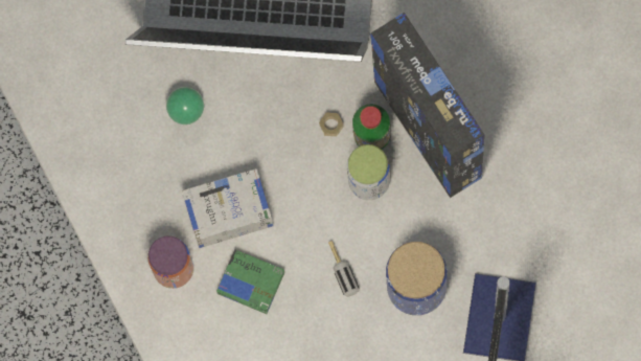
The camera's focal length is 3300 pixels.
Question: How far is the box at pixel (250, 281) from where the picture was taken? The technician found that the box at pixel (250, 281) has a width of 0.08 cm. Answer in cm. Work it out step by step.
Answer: 0.08 cm can't be right, so I'll go by the picture.
True size ≈ 8.0 cm
Endpoints: (225, 271), (275, 292)
Size in pixels = sqrt((275 - 225)^2 + (292 - 271)^2) = 54 px
Distance = focal length * true size / size in pixels = 3300 * 8.0 / 54 = 488.9 cm
